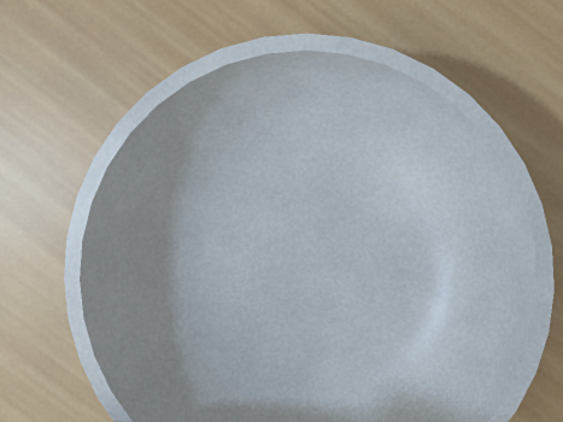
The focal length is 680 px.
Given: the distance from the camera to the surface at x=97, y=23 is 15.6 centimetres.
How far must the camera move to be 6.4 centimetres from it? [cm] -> Going by the figure you gave, it's 9.2 centimetres.
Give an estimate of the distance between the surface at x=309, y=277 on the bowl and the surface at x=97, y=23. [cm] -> 7.2 centimetres
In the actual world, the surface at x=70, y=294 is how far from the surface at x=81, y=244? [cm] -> I get 1 centimetre.
